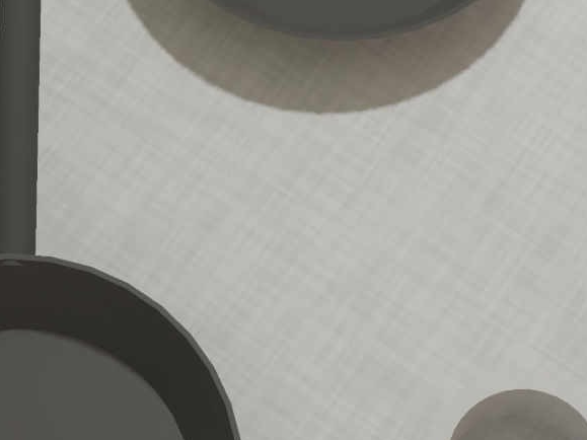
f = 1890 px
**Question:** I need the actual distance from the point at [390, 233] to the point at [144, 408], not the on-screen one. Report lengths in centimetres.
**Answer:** Taking depth into account, the point at [390, 233] and the point at [144, 408] are 16.1 centimetres apart.

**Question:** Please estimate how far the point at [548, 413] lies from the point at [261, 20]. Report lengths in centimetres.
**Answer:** A string stretched from the point at [548, 413] to the point at [261, 20] would measure 25.7 centimetres.

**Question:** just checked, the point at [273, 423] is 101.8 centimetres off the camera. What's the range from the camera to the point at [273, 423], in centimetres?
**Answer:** Seen from the camera, the point at [273, 423] lies at a depth of 101.8 centimetres.

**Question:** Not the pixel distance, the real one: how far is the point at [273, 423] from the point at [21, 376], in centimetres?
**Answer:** Taking depth into account, the point at [273, 423] and the point at [21, 376] are 13.9 centimetres apart.

